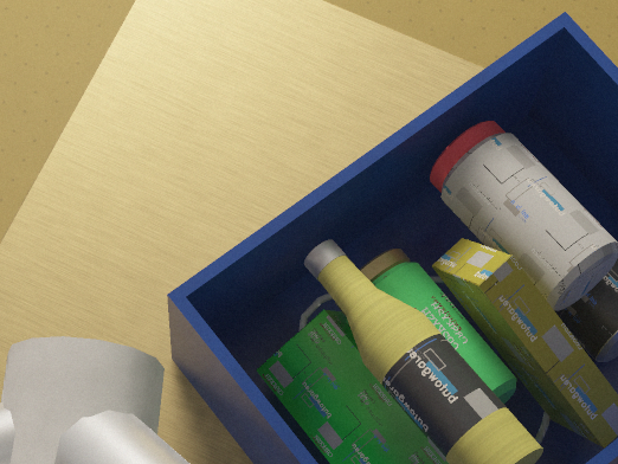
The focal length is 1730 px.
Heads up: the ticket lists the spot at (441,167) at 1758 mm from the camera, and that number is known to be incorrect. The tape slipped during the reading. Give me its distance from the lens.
1414 mm
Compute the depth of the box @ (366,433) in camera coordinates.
1371 mm
